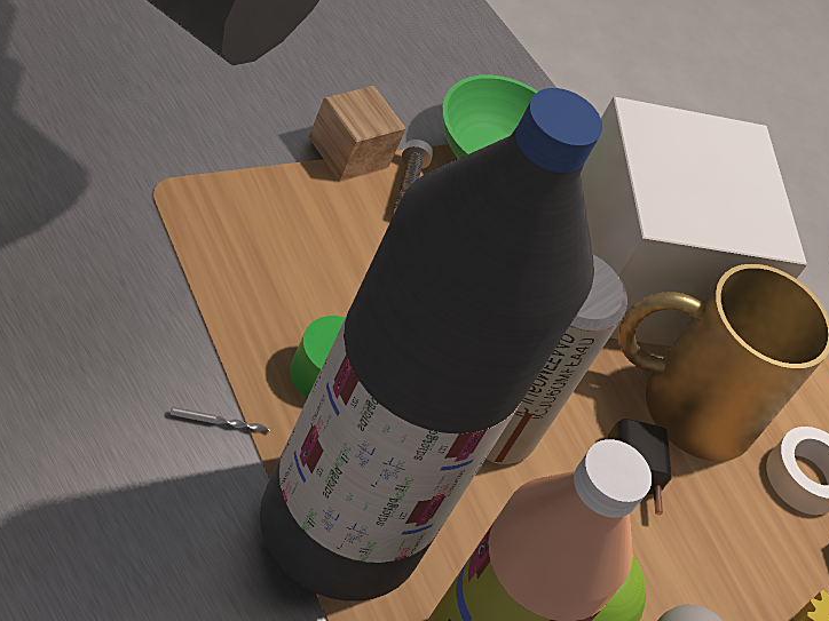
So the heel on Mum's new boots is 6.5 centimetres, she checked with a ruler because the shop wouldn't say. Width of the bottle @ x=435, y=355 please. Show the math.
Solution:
Depth ≈ 68.4 cm
Opposite edges: (355, 298), (530, 385)
Size in pixels = √((530 - 355)² + (385 - 298)²) = 195 px
Focal length ≈ 1600 px
Actual size = depth · size in pixels / focal length = 68.4 · 195 / 1600 = 8.3 cm
